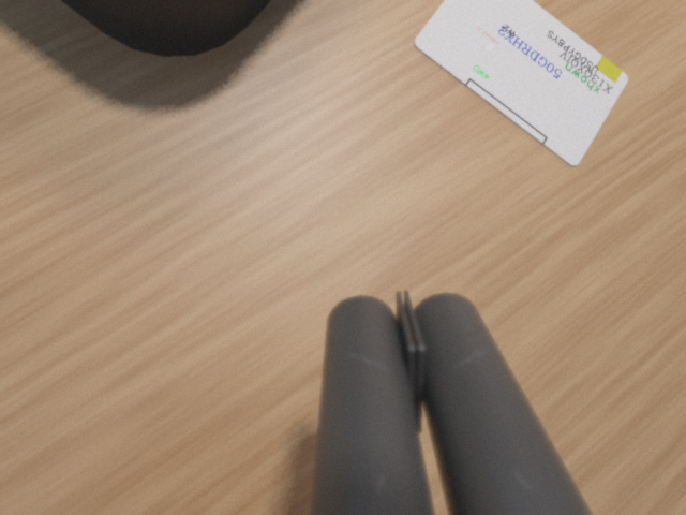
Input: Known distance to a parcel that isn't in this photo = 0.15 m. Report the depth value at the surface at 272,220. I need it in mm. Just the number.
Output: 160
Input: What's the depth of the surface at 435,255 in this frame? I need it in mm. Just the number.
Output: 169
